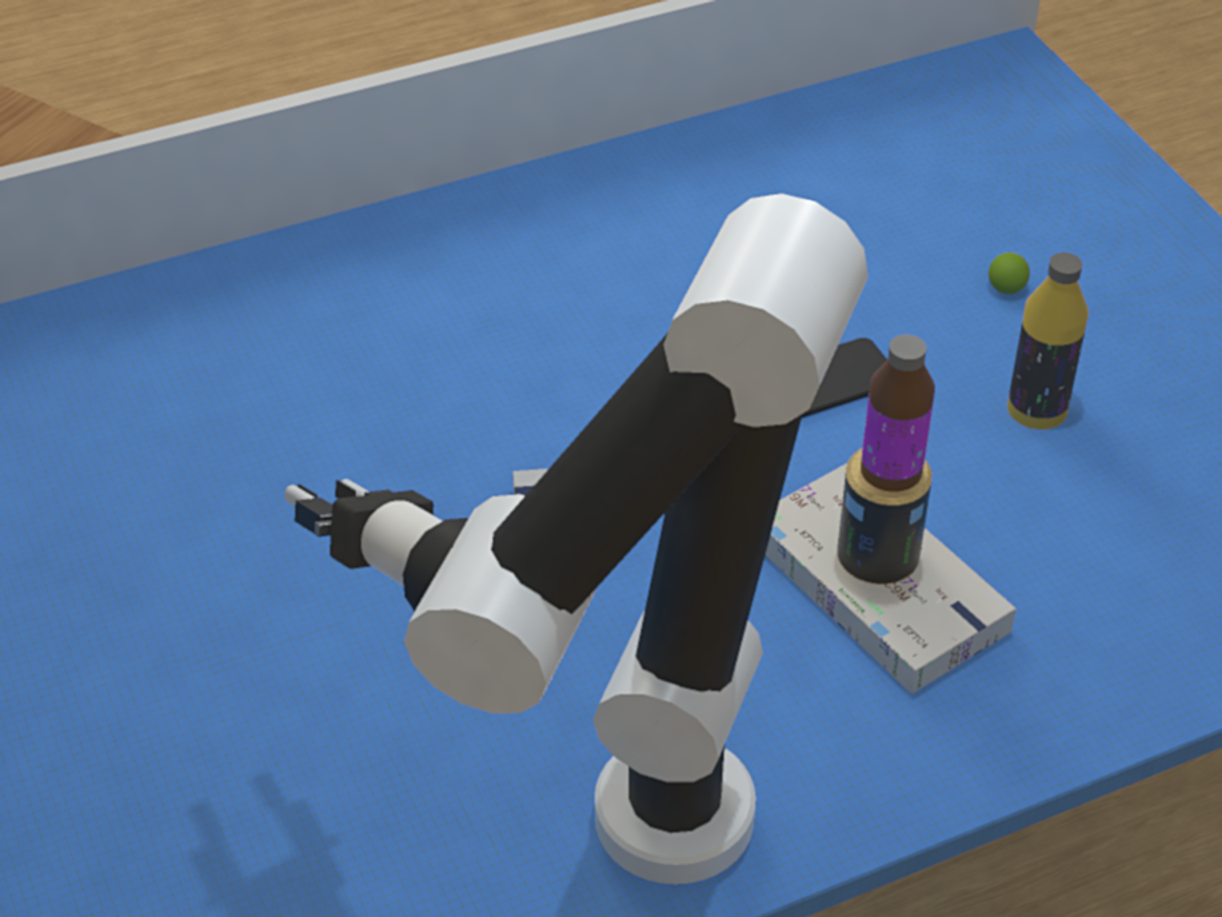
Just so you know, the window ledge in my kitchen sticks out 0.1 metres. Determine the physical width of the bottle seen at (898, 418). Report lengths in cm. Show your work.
Distance from the camera: about 175.7 cm
Edges: (868, 409), (930, 417)
Apparent size = sqrt((930 - 868)^2 + (417 - 409)^2) = 63 px
Focal length: about 2140 px
Physical size = distance from the camera * apparent size / focal length = 175.7 * 63 / 2140 = 5.2 cm
